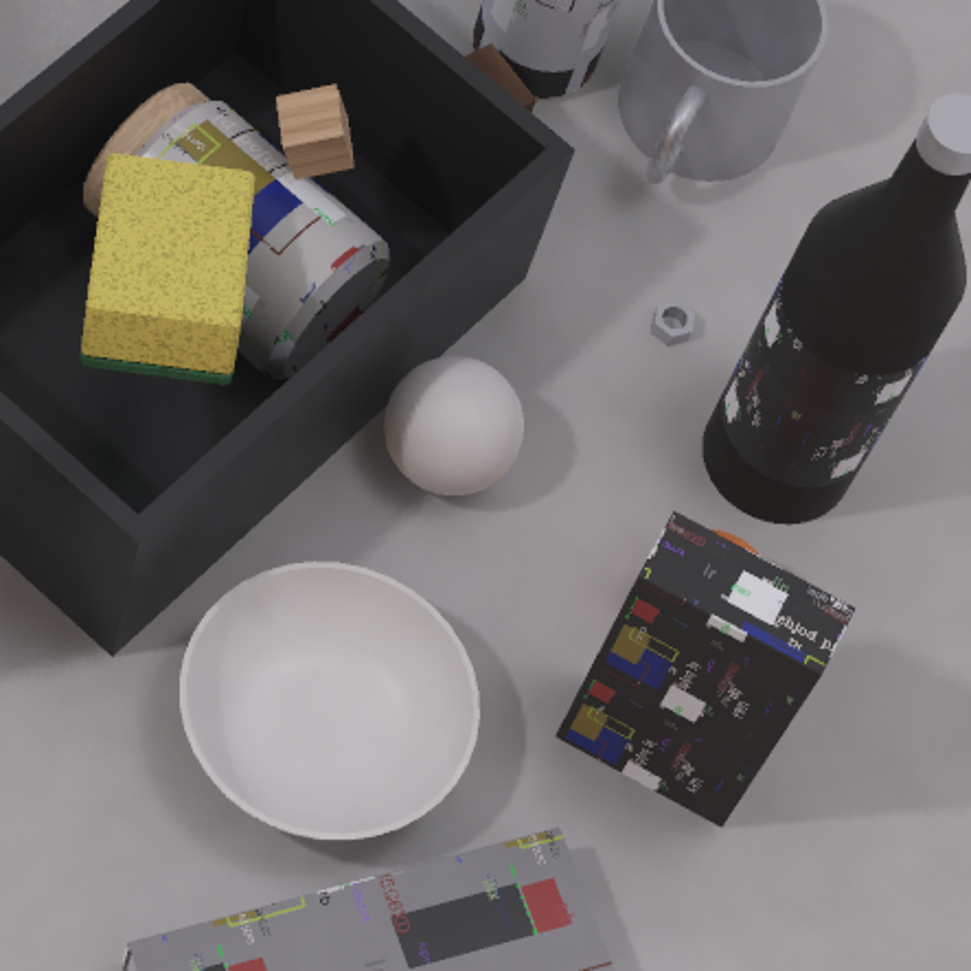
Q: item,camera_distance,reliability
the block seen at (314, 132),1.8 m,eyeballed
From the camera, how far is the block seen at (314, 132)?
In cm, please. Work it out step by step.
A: Physical size: about 3.2 cm
Opposite edges: (281, 138), (348, 125)
Size in the image = sqrt((348 - 281)^2 + (138 - 125)^2) = 68 px
Focal length: about 3660 px
Depth = focal length * physical size / size in the image = 3660 * 3.2 / 68 = 172.2 cm
